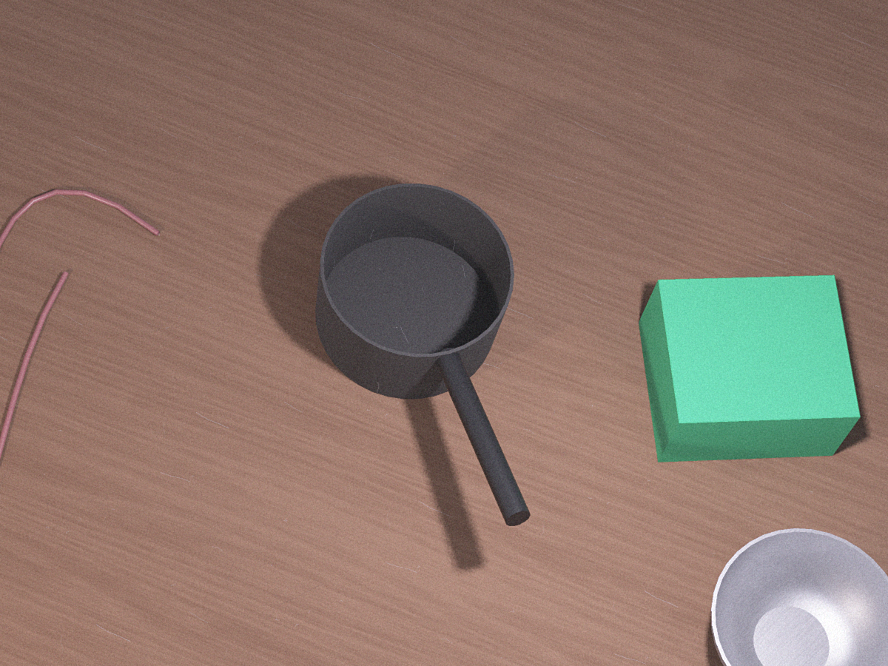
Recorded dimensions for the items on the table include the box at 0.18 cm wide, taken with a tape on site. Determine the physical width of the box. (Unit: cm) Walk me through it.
0.18 cm can't be right, so I'll go by the picture.
Distance from the camera ≈ 201.8 cm
Edges: (645, 371), (850, 363)
Apparent size = √((850 - 645)² + (371 - 363)²) = 205 px
Focal length ≈ 2270 px
Physical size = distance from the camera × apparent size / focal length = 201.8 × 205 / 2270 = 18.2 cm
